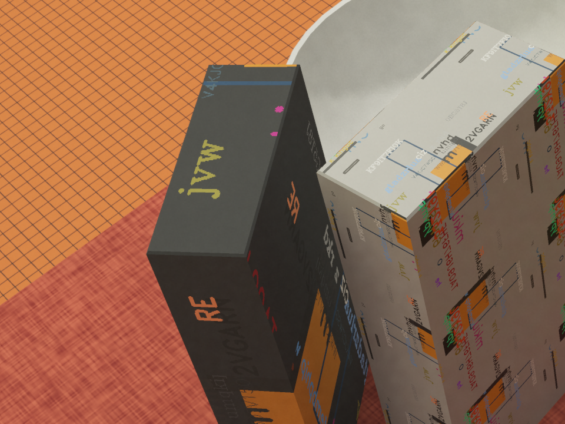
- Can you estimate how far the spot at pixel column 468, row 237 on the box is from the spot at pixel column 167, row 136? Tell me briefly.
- ~130.6 centimeters
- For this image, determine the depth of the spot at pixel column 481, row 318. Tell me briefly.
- Around 55 centimeters.
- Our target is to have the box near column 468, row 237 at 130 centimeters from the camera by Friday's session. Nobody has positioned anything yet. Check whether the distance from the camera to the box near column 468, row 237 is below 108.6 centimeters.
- Yes.
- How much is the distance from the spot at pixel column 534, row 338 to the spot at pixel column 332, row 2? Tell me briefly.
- Somewhere around 134.9 centimeters.
